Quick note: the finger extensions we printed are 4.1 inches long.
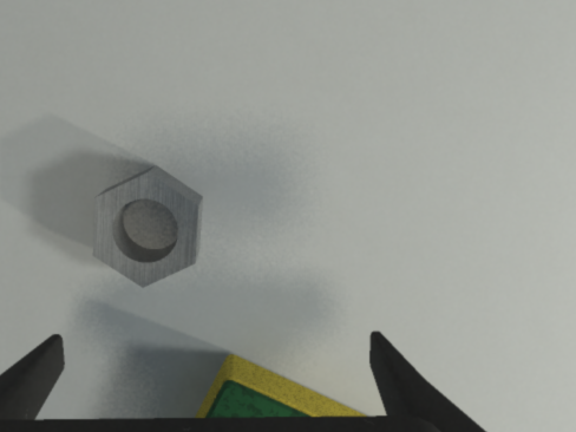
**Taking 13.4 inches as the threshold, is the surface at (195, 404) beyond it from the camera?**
no

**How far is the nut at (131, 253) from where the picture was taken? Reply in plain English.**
The distance from the camera to the nut at (131, 253) is 10.3 inches.

